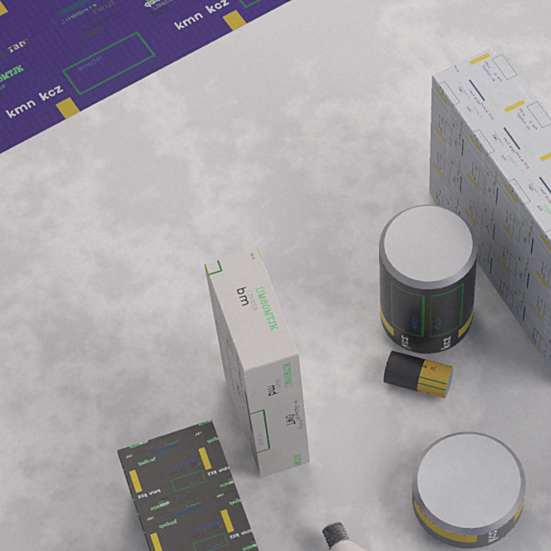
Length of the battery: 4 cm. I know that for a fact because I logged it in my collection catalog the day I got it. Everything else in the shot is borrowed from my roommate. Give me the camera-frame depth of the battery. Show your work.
Actual span = 4.0 cm (as stated)
Edges: (385, 365), (450, 383)
Apparent span = sqrt((450 - 385)^2 + (383 - 365)^2) = 67 px
Focal length: about 1860 px
Depth = focal length * actual span / apparent span = 1860 * 4.0 / 67 = 111.0 cm
